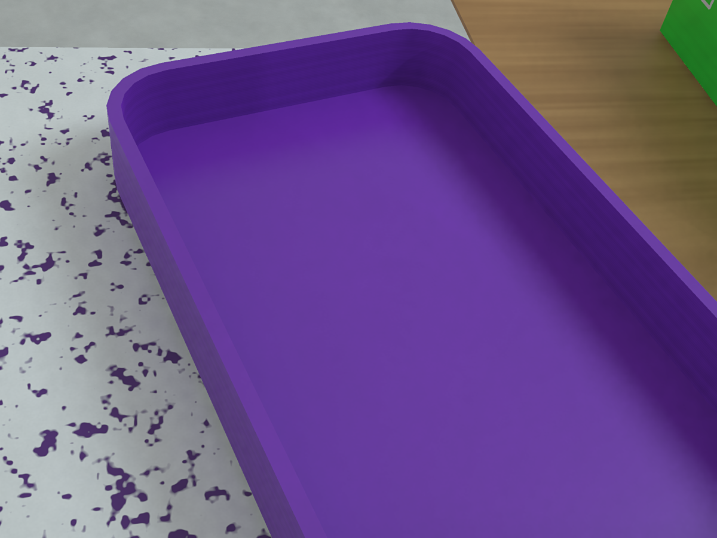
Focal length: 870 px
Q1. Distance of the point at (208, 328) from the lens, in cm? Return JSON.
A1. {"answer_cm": 20.1}

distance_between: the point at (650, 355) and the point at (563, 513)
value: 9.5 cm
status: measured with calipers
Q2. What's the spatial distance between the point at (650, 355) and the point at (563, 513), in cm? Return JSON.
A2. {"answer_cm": 9.5}

